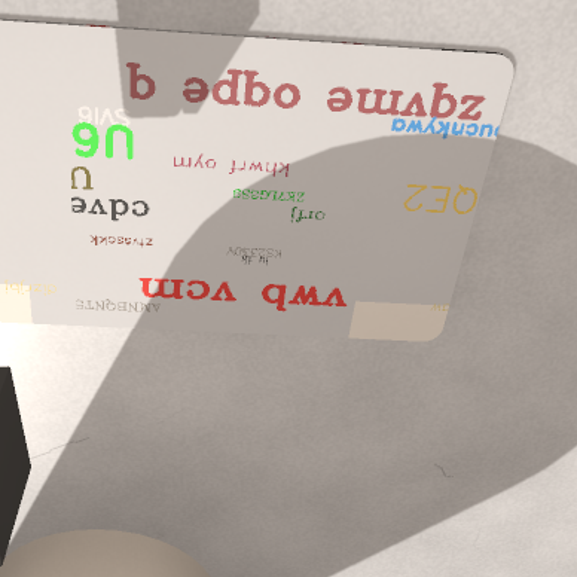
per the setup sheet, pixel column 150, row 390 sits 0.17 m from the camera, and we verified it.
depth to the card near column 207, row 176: 0.14 m.
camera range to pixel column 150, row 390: 0.17 m.
